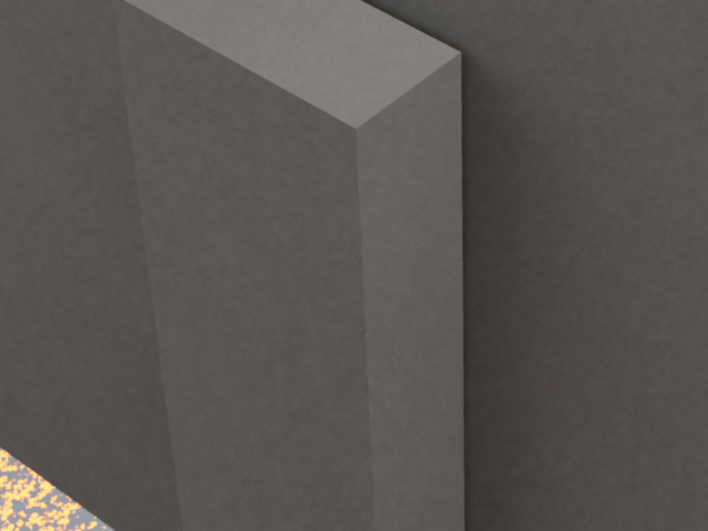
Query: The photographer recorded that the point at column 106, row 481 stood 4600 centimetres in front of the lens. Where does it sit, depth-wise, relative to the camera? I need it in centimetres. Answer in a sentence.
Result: It looks closer to 56 centimetres, so I'd double-check that 4600 centimetres.
